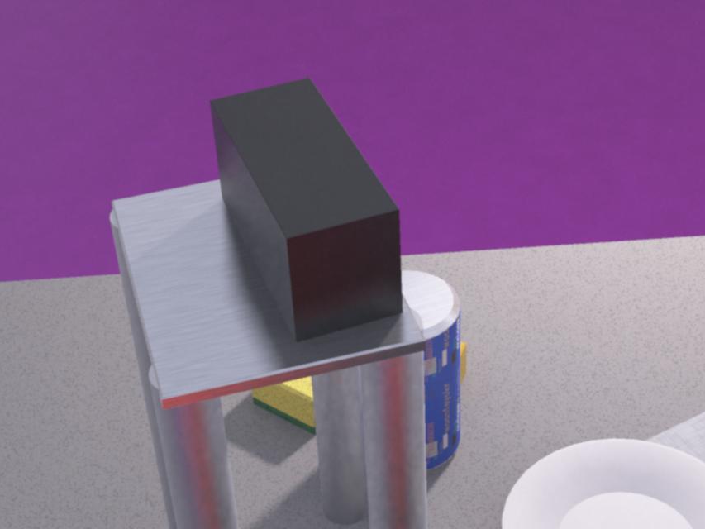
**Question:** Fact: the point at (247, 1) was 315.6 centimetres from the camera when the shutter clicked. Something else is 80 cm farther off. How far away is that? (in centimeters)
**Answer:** 395.6

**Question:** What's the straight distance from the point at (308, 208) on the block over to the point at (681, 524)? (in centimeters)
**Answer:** 38.3

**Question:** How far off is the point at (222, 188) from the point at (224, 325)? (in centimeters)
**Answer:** 9.5

